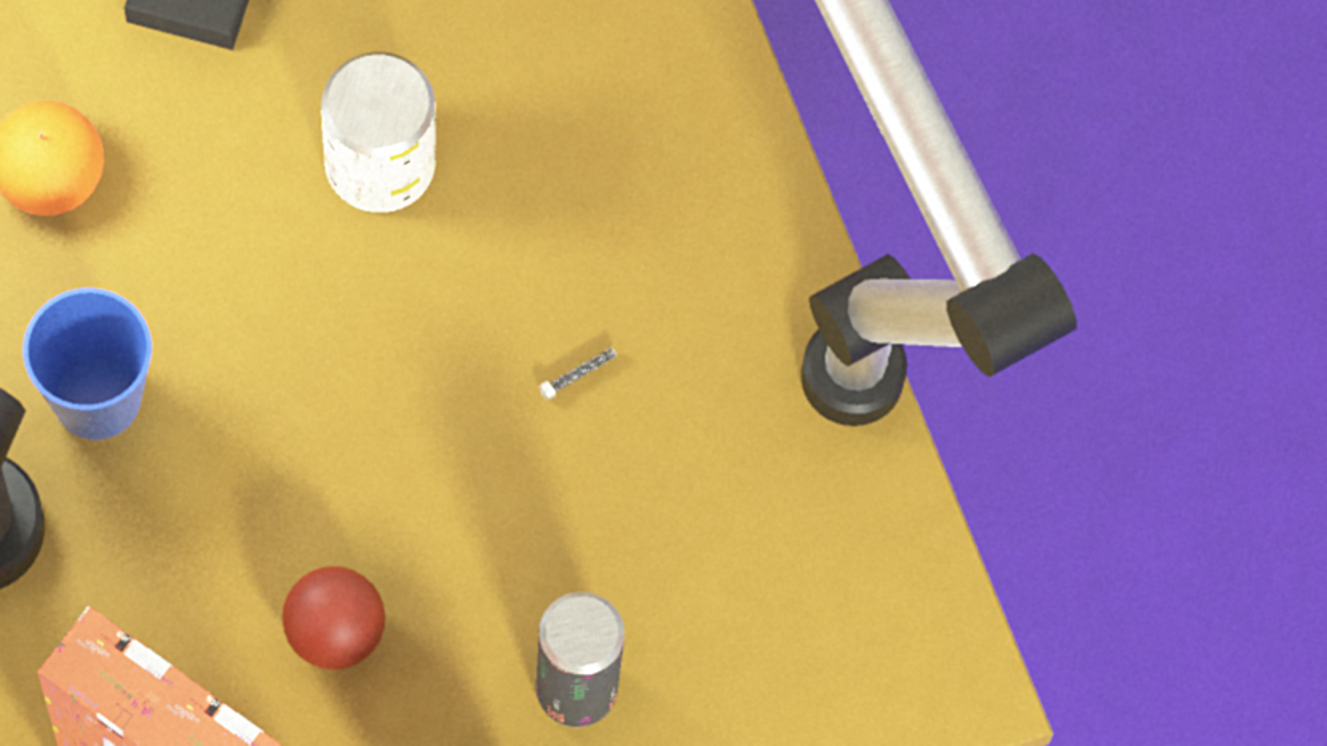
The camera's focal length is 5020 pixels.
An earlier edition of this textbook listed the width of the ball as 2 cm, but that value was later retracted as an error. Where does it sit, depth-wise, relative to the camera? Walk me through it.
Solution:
True size ≈ 6.4 cm
Opposite edges: (283, 617), (384, 617)
Apparent size = 384 − 283 = 101 px
Depth = focal length × true size / apparent size = 5020 × 6.4 / 101 = 318.1 cm
